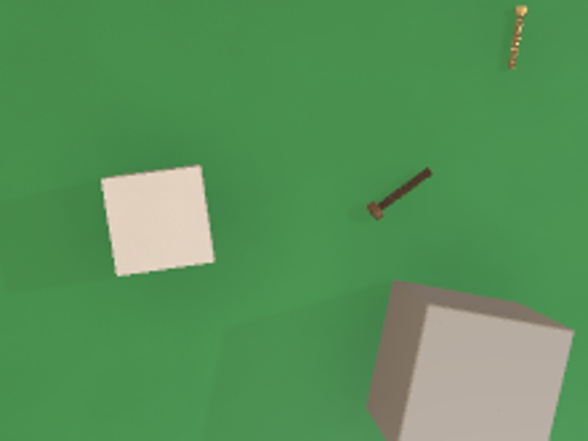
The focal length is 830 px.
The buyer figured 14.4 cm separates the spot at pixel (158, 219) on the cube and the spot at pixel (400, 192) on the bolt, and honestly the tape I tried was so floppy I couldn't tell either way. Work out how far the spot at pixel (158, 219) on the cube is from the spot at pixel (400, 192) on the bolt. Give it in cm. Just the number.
9.9
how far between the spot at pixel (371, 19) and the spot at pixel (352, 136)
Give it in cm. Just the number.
4.7
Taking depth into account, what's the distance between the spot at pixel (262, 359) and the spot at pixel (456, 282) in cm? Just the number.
8.7
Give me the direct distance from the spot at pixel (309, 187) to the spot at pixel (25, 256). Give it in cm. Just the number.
11.5
